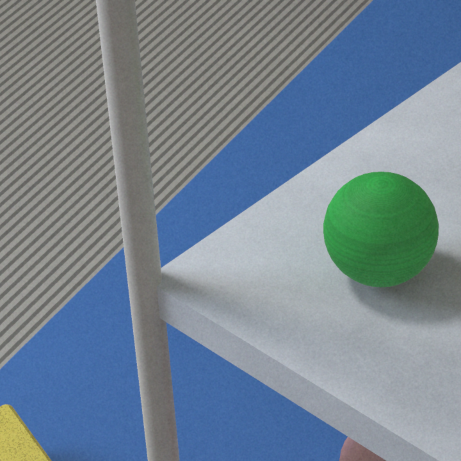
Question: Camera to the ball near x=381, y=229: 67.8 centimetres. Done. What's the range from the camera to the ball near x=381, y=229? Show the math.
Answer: Distance from the camera ≈ 67.8 cm (from the question)
There's nothing to calculate: the depth is 67.8 cm.
